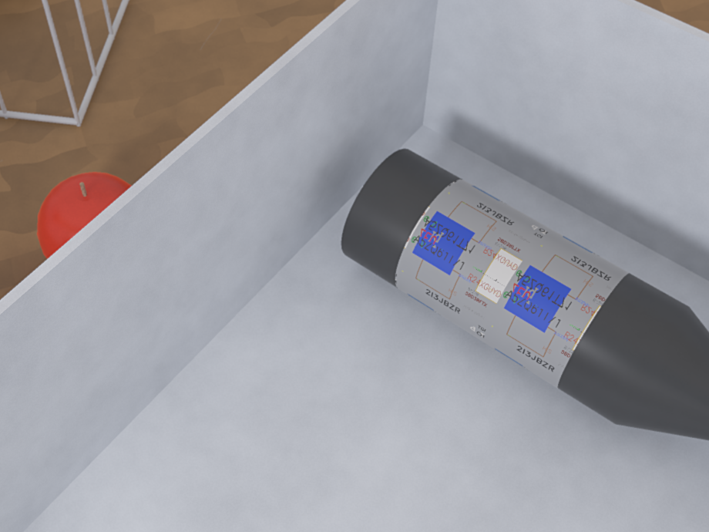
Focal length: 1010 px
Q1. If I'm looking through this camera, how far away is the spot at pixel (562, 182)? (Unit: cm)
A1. 66.7cm

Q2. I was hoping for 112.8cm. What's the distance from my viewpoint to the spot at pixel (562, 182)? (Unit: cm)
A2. 66.7cm

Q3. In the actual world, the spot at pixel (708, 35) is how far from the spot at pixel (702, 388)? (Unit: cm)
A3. 18.2cm

